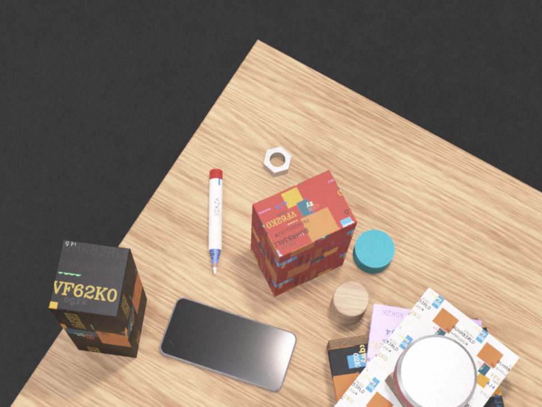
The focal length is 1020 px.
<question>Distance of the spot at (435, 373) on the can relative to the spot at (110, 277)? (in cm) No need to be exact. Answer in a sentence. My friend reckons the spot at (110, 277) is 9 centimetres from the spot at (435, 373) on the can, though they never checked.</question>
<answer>The spot at (435, 373) on the can and the spot at (110, 277) are 35 centimetres apart.</answer>
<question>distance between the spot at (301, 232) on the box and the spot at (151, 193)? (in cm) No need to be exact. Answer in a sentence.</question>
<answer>Measured in 3D, the distance from the spot at (301, 232) on the box to the spot at (151, 193) is 106 centimetres.</answer>
